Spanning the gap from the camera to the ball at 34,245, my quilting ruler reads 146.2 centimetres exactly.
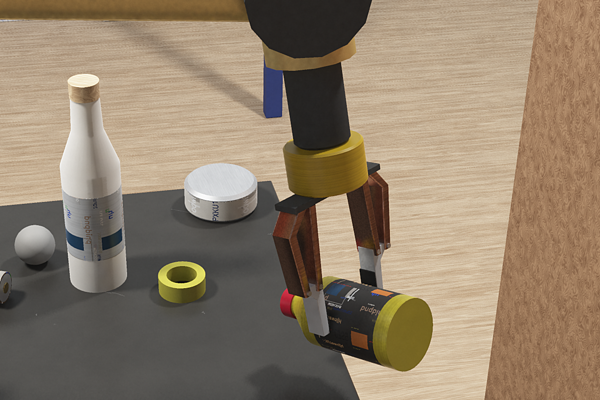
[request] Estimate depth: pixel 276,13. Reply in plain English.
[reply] It's 107.7 centimetres away.
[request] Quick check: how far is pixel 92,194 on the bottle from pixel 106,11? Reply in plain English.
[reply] Straight line: 36.5 centimetres.
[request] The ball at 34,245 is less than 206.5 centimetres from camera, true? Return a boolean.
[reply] true
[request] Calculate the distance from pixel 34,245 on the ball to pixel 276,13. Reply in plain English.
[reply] It comes to 54.1 centimetres.
